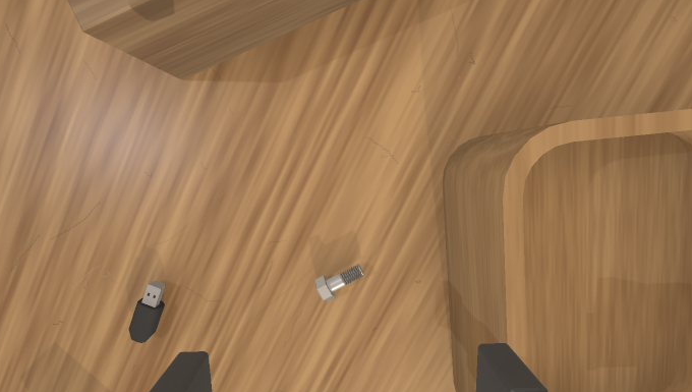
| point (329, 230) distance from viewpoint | 0.199 m |
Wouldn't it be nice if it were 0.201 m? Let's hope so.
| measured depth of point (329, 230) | 0.199 m |
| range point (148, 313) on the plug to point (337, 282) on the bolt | 0.108 m |
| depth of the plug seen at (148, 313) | 0.19 m |
